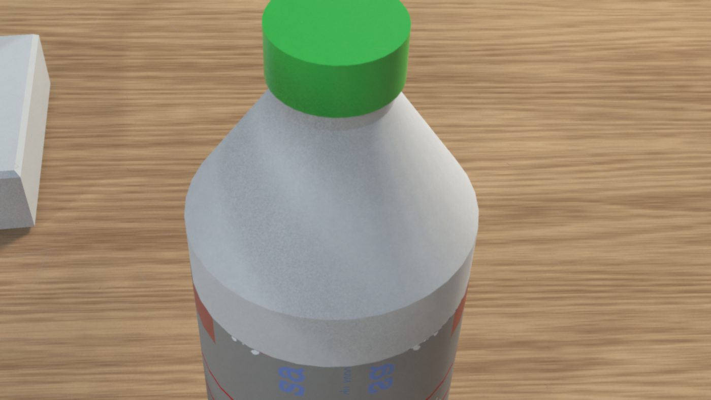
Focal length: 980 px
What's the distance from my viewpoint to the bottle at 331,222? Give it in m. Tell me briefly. The bottle at 331,222 is at a depth of 0.204 meters.
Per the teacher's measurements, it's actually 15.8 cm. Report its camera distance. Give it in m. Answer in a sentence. The z-distance from the camera to the bottle at 331,222 is 0.158 meters.
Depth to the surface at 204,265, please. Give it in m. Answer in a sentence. In camera coordinates, the surface at 204,265 has a depth of 0.169 meters.
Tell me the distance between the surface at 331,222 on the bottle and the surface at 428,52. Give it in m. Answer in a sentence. Measured point to point, the surface at 331,222 on the bottle and the surface at 428,52 are 0.222 meters apart.
